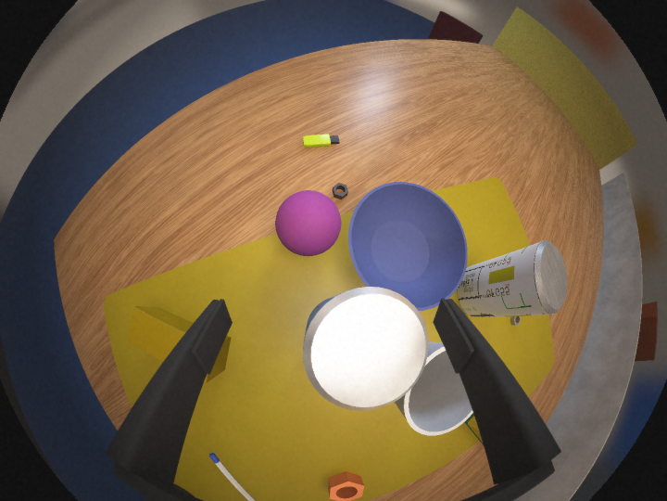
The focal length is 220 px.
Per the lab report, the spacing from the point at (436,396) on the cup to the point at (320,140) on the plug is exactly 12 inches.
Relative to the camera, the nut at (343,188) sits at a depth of 9.8 inches.
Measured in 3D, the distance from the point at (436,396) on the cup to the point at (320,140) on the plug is 12 inches.
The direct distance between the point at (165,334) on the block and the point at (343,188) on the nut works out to 9.4 inches.
